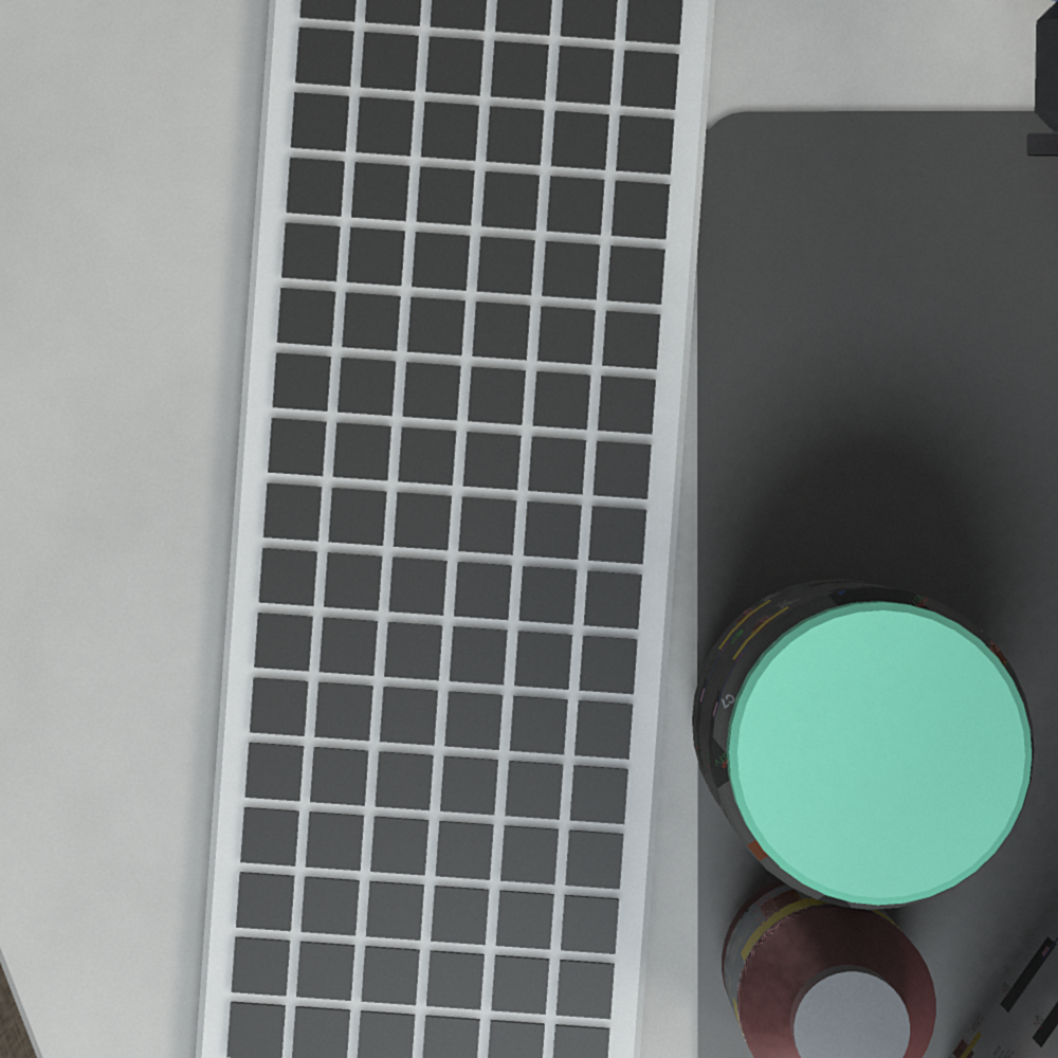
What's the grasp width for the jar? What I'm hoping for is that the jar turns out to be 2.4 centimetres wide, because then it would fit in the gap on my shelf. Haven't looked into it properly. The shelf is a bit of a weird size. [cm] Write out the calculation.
Distance from the camera ≈ 86.1 cm
Edge pixels: (732, 826), (999, 649)
Apparent size = √((999 - 732)² + (826 - 649)²) = 320 px
Focal length ≈ 3300 px
True size = distance from the camera × apparent size / focal length = 86.1 × 320 / 3300 = 8.3 cm
